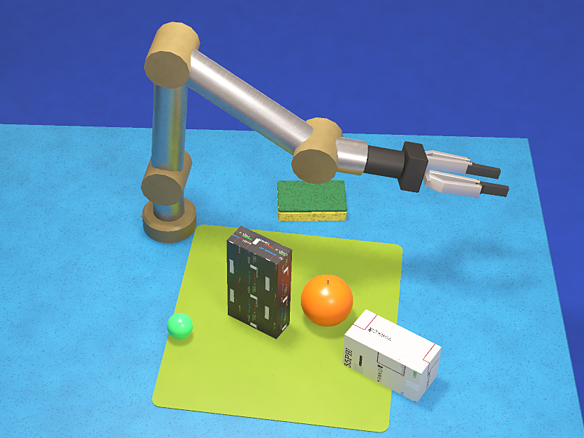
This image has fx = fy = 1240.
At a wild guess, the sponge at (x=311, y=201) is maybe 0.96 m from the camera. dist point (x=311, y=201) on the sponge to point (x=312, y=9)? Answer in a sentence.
It comes to 1.7 m.
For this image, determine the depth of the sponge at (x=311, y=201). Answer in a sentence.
I'd estimate 2.08 m.
